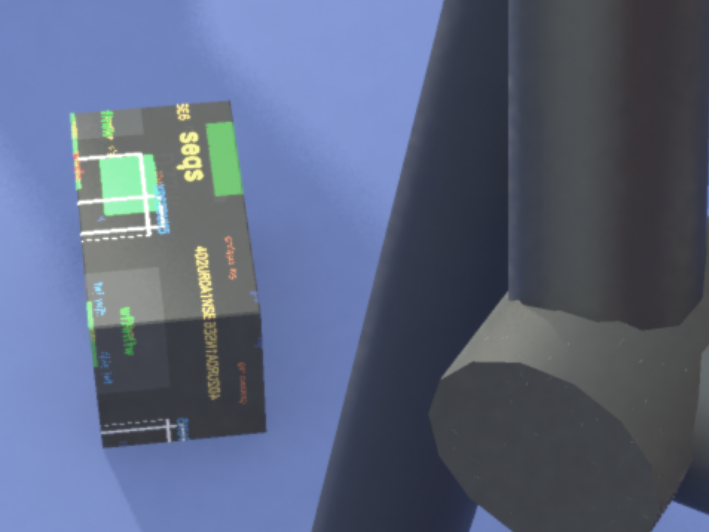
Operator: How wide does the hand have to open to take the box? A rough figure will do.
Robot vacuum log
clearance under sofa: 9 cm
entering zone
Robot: The box: about 7 cm.
